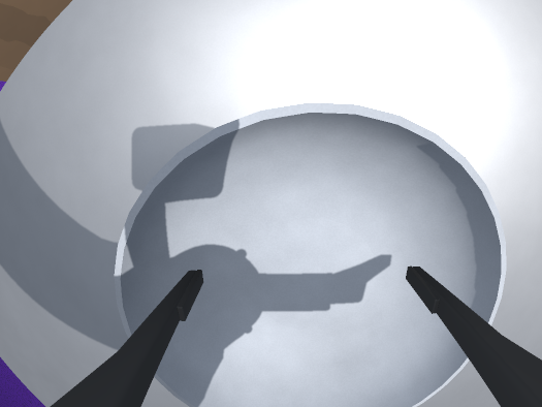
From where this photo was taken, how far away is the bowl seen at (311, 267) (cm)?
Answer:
Approx. 14.6 centimeters.
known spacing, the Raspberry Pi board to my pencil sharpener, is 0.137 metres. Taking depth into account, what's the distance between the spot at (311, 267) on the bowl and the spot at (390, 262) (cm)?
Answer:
Approx. 4.2 centimeters.
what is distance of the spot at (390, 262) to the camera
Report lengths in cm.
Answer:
Approx. 14.2 centimeters.
